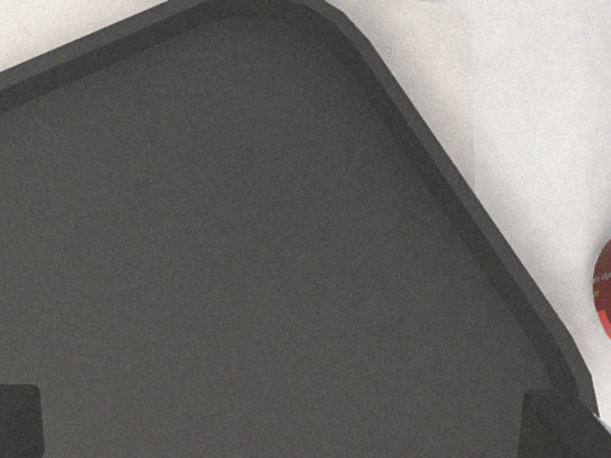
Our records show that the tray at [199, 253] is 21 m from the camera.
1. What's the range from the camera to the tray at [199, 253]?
I think there's been a mix-up: it looks like 21.3 centimeters, not 21 m.
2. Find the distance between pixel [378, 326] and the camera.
21.8 centimeters
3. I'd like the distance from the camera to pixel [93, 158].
21.5 centimeters
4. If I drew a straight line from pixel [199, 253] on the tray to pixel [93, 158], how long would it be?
4.6 centimeters
